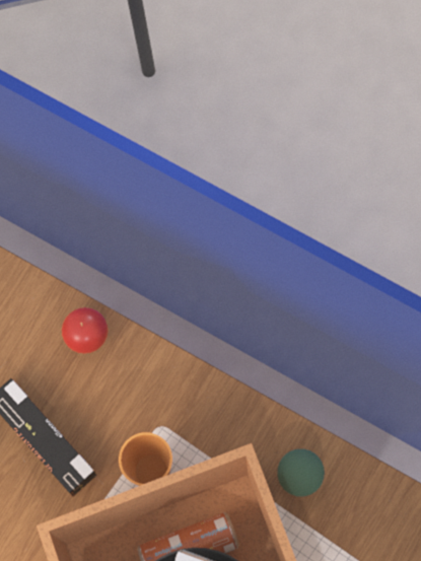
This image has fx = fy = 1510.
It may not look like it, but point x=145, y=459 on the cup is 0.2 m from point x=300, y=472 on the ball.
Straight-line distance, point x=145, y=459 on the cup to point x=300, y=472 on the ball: 0.2 m.
